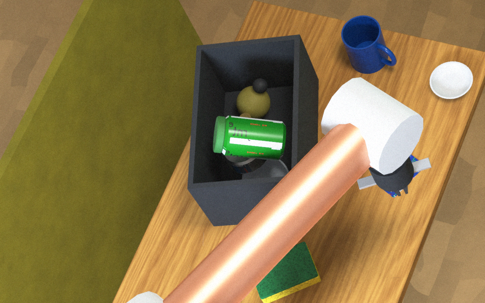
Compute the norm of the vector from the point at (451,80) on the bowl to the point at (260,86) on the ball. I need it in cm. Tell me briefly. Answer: roughly 36 cm
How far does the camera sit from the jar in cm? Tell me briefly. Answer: The jar sits about 222 cm away.
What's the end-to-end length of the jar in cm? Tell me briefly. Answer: It's 13 cm long.
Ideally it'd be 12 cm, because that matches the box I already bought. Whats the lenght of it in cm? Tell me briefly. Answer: Roughly 13 cm at its longest.
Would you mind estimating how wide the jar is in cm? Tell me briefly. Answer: Approximately 7 cm.
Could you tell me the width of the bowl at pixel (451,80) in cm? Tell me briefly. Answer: 8 cm
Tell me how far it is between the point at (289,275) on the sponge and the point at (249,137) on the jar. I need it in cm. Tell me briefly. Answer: I get 26 cm.
